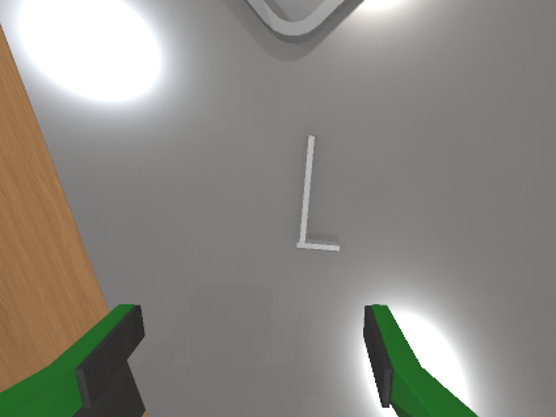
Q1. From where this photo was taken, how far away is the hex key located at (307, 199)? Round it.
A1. 20 centimetres

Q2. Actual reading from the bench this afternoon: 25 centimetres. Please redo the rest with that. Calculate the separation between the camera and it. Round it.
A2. 25 centimetres

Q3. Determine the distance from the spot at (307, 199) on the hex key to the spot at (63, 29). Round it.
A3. 20 centimetres

